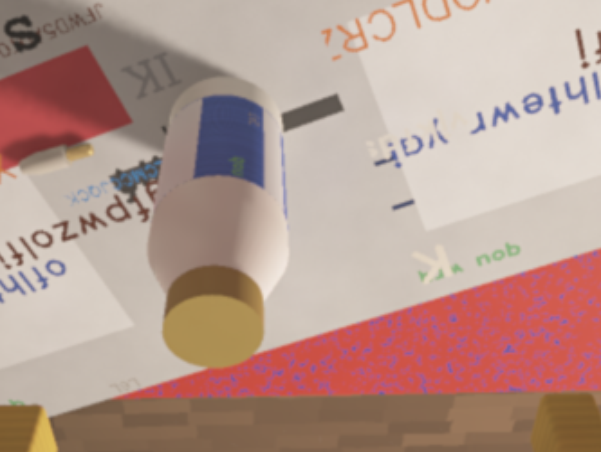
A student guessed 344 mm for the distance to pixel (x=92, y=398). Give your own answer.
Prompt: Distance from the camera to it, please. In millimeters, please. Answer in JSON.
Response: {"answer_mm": 427}

